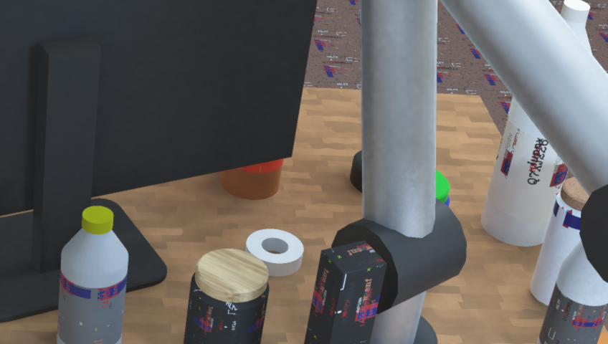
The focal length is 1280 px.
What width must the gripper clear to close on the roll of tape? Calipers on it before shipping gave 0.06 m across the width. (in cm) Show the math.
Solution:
True size ~ 6.0 cm (as stated)
Answer: 6.0 cm
